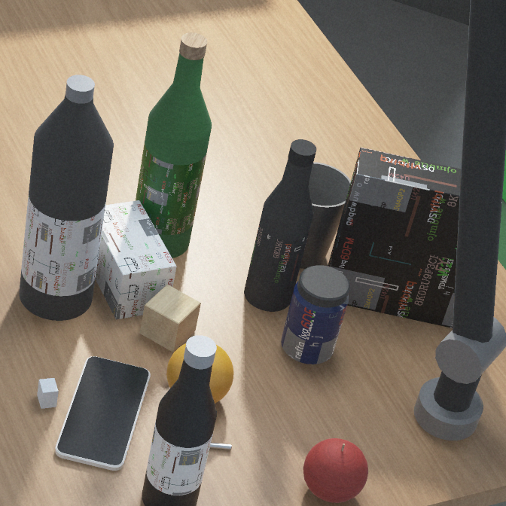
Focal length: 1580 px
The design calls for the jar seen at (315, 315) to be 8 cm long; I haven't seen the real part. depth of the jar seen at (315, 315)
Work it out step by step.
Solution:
Actual span ≈ 11.8 cm
Endpoints: (302, 362), (328, 267)
Span in the image = √((328 − 302)² + (362 − 267)²) = 98 px
Depth = focal length × actual span / span in the image = 1580 × 11.8 / 98 = 190.2 cm
